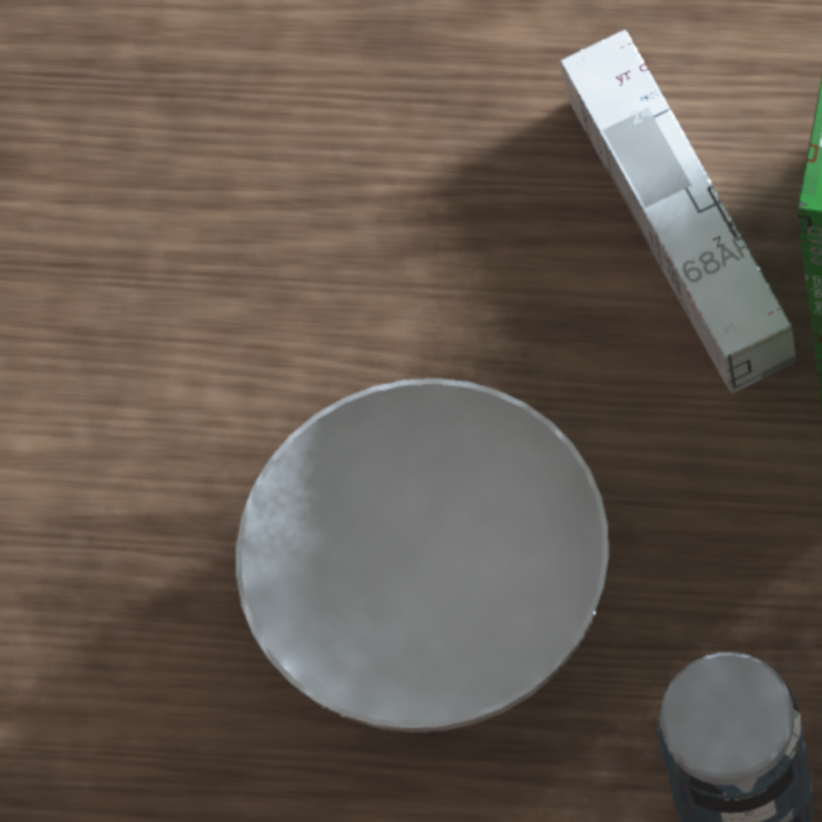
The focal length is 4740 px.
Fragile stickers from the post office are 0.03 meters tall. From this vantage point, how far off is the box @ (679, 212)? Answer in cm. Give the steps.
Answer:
Physical span ≈ 4.5 cm
Opposite edges: (642, 231), (715, 190)
Span in pixels = √((715 - 642)² + (231 - 190)²) = 84 px
Depth = focal length · physical span / span in pixels = 4740 · 4.5 / 84 = 253.9 cm
